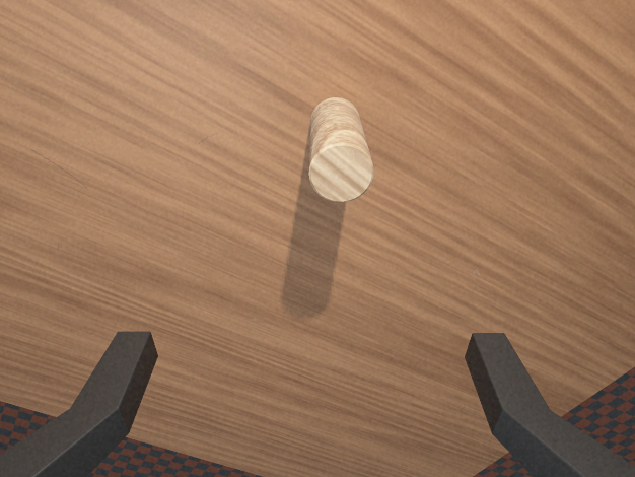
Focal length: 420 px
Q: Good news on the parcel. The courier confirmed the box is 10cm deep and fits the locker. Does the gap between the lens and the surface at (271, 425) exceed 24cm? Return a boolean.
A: True
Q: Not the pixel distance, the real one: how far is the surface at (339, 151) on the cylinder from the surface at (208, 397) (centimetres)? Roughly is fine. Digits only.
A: 28
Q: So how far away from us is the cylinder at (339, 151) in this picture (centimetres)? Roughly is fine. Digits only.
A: 17
